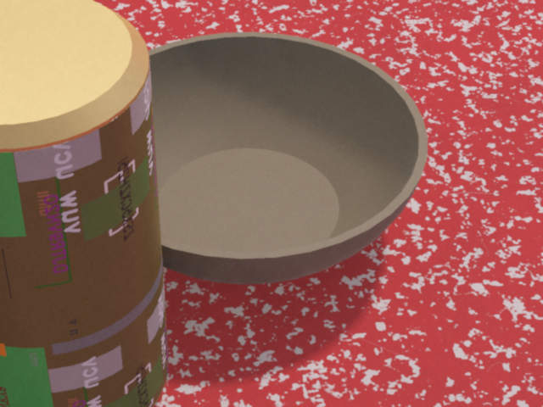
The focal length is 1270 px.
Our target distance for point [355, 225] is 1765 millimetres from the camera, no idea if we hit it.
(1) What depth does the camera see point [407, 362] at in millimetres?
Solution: about 401 millimetres
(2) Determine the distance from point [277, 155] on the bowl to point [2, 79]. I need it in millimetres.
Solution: about 178 millimetres
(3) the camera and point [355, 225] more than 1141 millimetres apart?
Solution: no
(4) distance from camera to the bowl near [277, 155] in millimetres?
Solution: about 470 millimetres
